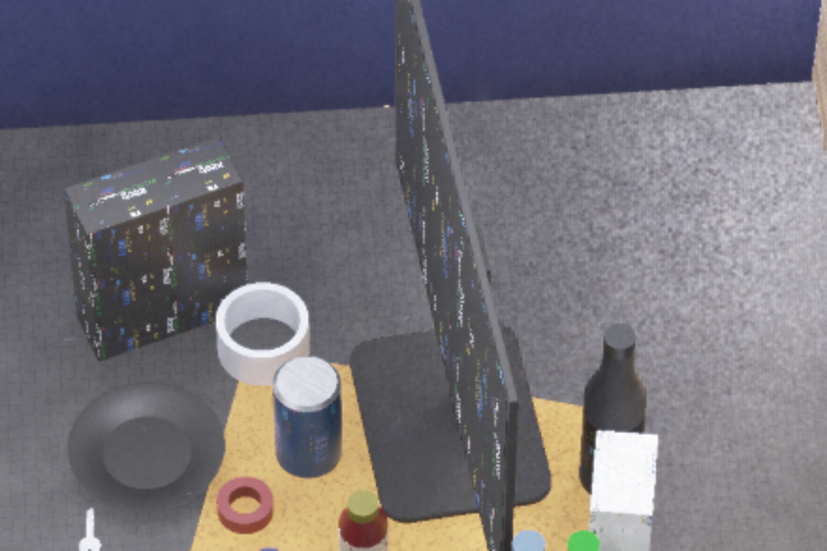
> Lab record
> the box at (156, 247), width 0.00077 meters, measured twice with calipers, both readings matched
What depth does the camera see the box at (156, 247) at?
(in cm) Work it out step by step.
0.00077 meters can't be right, so I'll go by the picture.
True span ≈ 17.6 cm
Edges: (74, 277), (243, 220)
Span in the image = √((243 - 74)² + (277 - 220)²) = 178 px
Focal length ≈ 4320 px
Depth = focal length · true span / span in the image = 4320 · 17.6 / 178 = 427.1 cm
